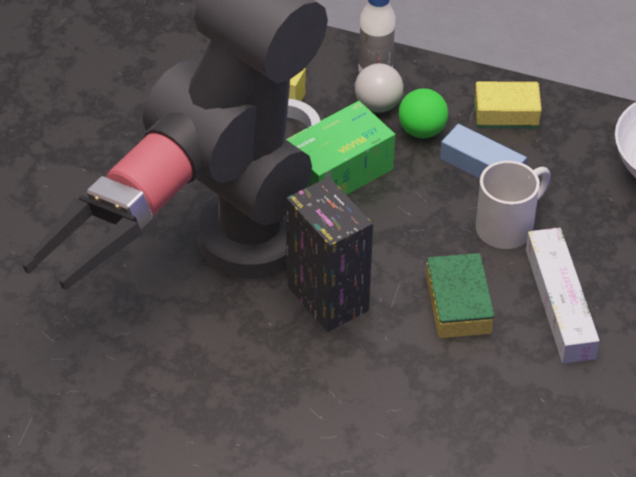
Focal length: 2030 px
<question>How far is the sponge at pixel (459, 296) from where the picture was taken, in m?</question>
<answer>2.53</answer>
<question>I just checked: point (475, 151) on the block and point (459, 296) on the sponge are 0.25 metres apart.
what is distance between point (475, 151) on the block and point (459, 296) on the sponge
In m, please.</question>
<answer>0.25</answer>
